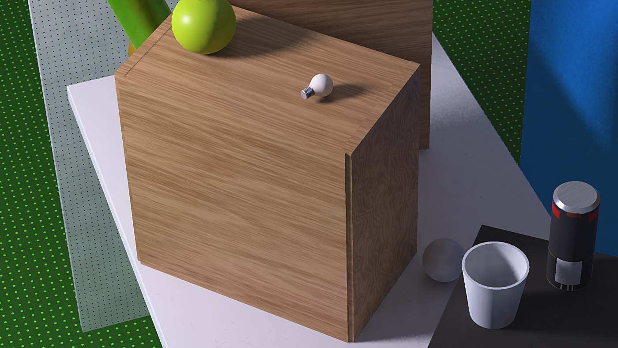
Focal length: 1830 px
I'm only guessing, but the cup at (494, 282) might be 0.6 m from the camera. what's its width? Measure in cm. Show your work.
Depth: about 206.2 cm
Endpoints: (465, 289), (525, 279)
Apparent span = sqrt((525 - 465)^2 + (289 - 279)^2) = 61 px
True span = depth * apparent span / focal length = 206.2 * 61 / 1830 = 6.9 cm
